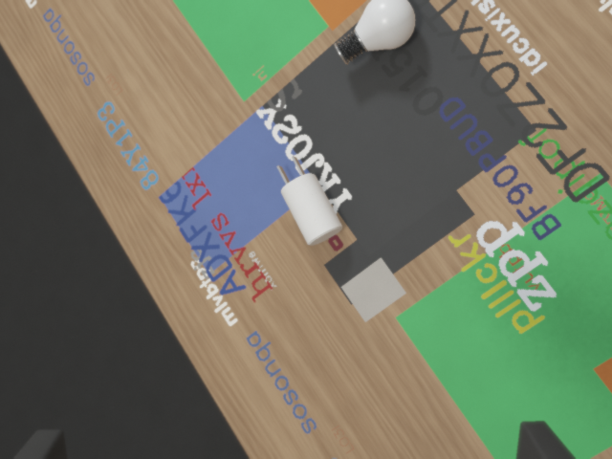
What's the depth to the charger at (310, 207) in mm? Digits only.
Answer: 392
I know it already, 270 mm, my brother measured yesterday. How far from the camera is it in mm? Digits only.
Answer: 270
